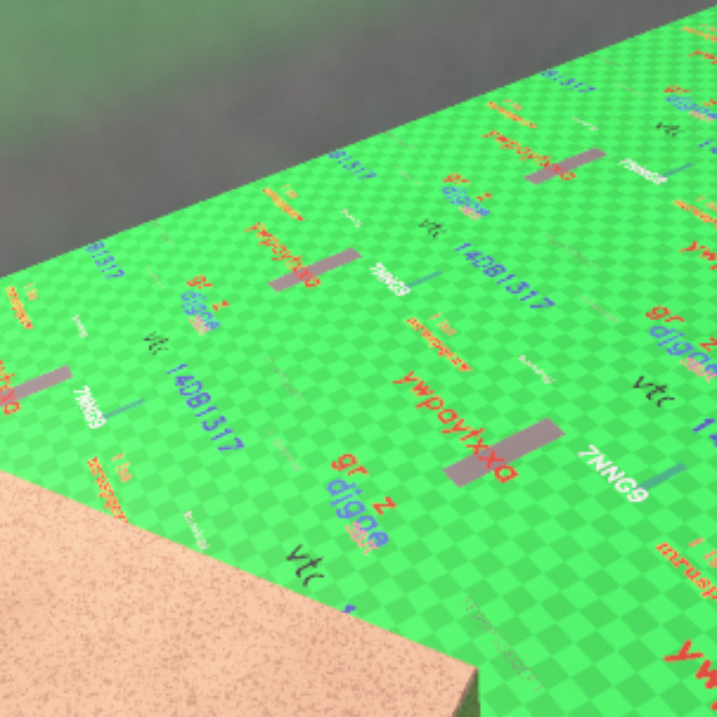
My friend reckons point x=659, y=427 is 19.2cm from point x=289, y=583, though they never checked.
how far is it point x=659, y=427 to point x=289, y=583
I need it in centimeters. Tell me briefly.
The distance is about 16.5cm.
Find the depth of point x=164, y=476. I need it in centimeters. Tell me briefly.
That's 38.5cm.
